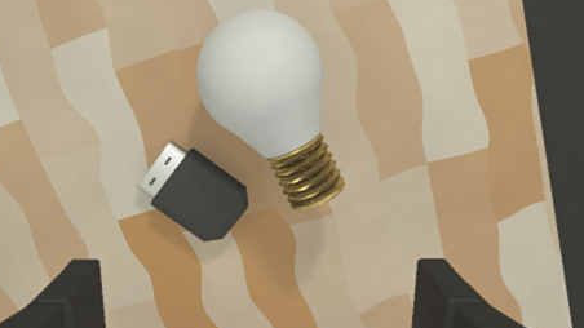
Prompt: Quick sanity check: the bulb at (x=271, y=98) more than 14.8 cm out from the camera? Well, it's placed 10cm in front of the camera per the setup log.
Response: no

